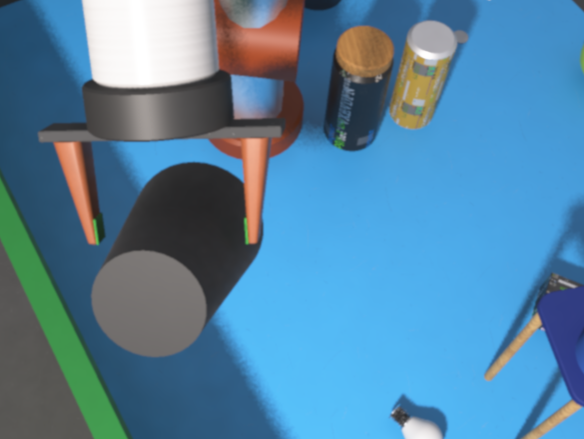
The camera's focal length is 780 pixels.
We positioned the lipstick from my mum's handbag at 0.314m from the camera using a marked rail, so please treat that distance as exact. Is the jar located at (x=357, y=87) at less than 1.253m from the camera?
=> yes
